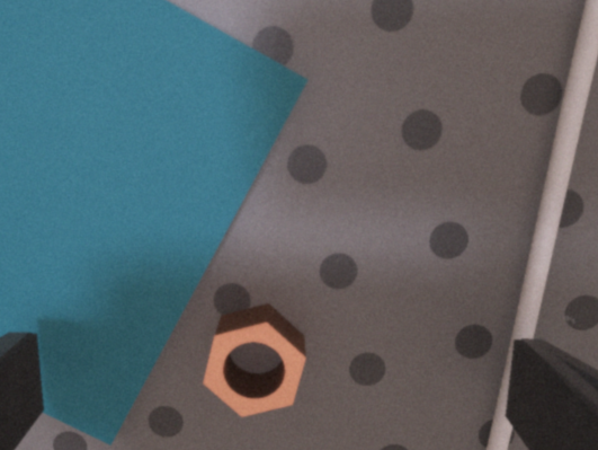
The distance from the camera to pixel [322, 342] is 0.12m.
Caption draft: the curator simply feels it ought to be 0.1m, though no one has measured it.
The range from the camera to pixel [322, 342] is 0.12m.
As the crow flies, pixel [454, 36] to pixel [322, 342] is 0.07m.
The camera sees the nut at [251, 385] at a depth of 0.12m.
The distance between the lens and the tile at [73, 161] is 0.11m.
